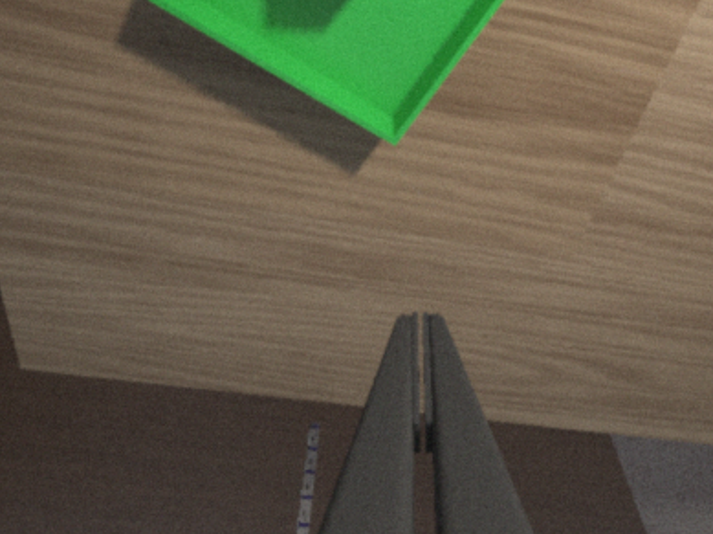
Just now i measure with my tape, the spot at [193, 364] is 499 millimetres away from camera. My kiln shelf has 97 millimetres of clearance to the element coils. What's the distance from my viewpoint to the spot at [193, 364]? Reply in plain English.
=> The spot at [193, 364] is at a depth of 499 millimetres.
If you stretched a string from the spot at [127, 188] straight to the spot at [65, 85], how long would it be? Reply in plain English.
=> In the real scene, the spot at [127, 188] and the spot at [65, 85] are separated by 75 millimetres, point to point.
